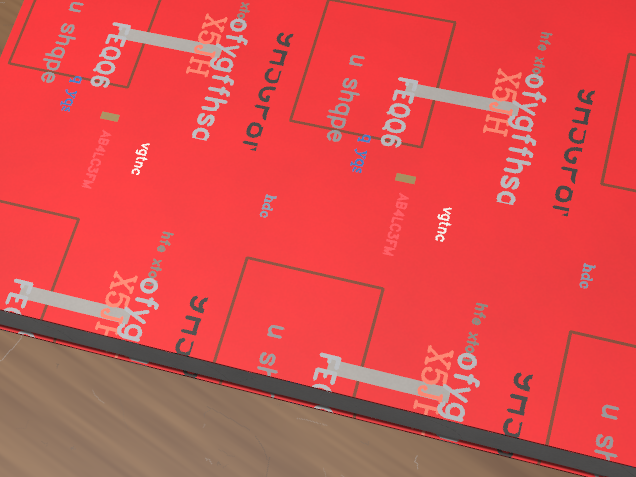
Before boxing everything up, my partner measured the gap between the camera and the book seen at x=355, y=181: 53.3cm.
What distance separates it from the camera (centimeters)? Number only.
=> 53.3
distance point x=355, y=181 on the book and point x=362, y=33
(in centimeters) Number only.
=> 6.9
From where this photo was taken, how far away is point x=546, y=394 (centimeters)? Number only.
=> 49.3
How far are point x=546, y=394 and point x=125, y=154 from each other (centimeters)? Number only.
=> 19
